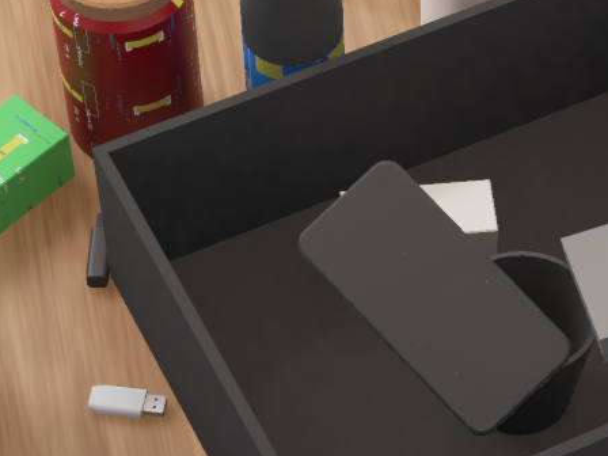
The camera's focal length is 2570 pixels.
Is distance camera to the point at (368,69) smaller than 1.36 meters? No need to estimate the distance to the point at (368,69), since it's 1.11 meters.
yes
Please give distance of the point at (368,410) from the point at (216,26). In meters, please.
0.24
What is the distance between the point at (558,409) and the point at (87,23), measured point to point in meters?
0.26
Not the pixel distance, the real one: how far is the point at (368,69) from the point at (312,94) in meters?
0.03
